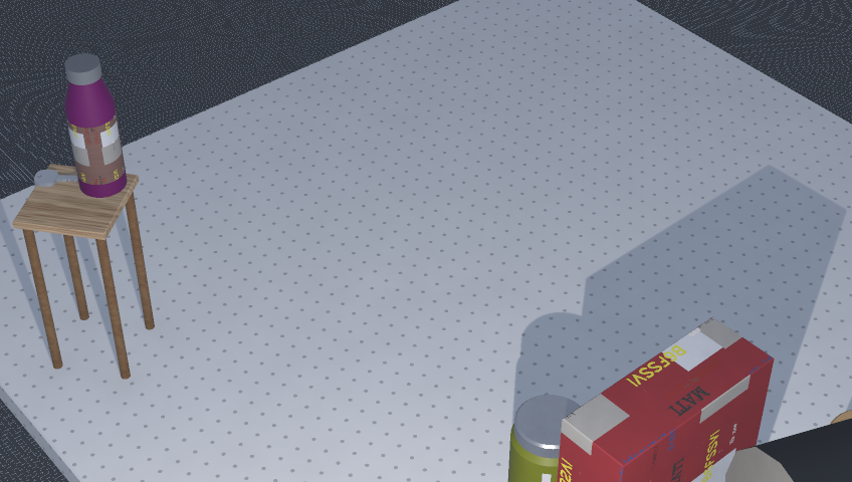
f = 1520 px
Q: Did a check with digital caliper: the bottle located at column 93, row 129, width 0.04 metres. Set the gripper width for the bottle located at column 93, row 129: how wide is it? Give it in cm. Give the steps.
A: Physical size = 4.0 cm (from the question)
Answer: 4.0 cm
